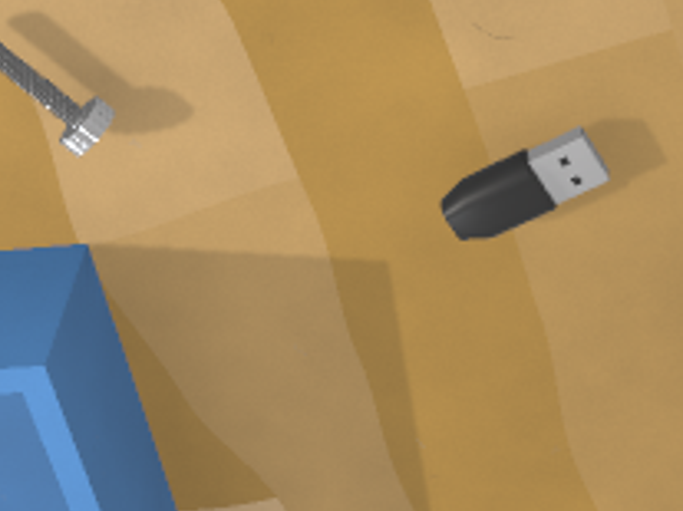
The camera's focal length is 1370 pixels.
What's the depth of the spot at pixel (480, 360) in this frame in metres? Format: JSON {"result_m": 0.315}
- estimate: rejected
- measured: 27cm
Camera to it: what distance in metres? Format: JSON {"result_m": 0.27}
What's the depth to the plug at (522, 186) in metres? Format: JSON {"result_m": 0.234}
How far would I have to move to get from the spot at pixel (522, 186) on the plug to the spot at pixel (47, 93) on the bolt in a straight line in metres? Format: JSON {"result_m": 0.082}
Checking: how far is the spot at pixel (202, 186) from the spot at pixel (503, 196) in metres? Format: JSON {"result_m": 0.055}
